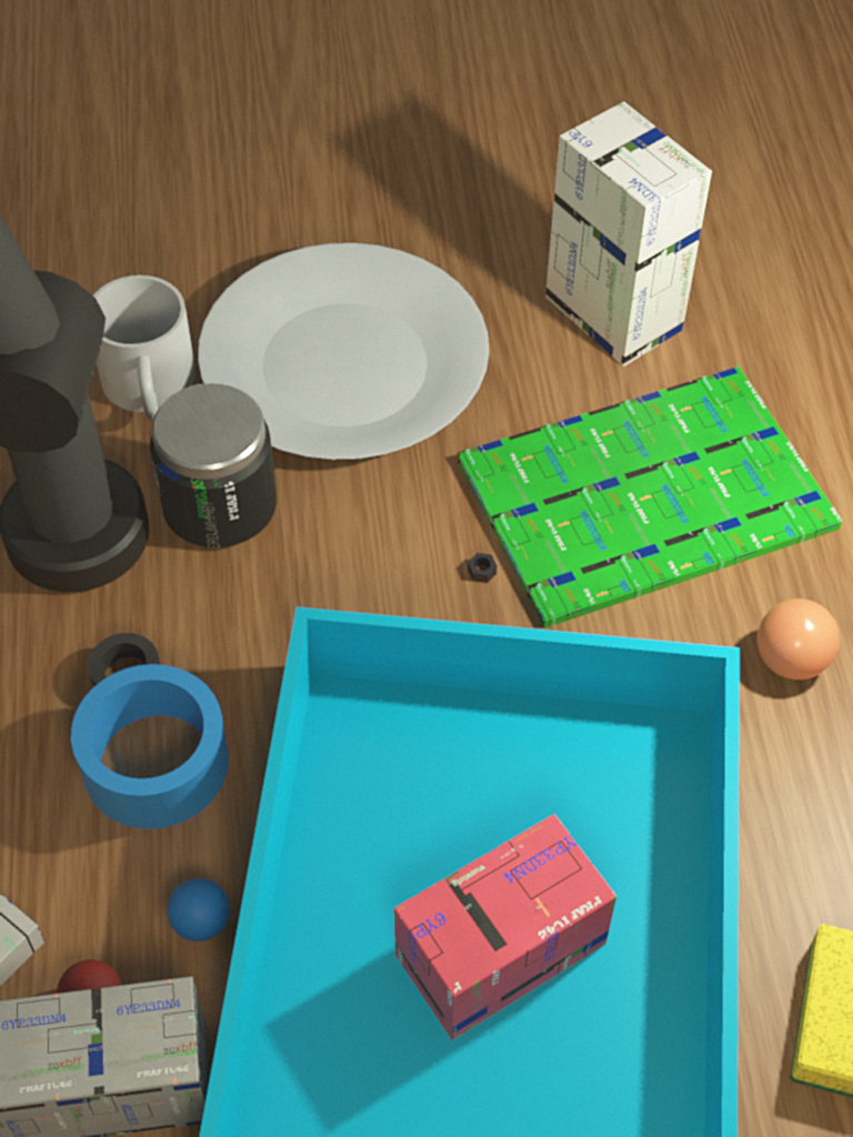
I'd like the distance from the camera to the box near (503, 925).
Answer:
It's 40.9 inches away.
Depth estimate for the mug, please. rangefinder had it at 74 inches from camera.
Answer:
That's 74 inches.
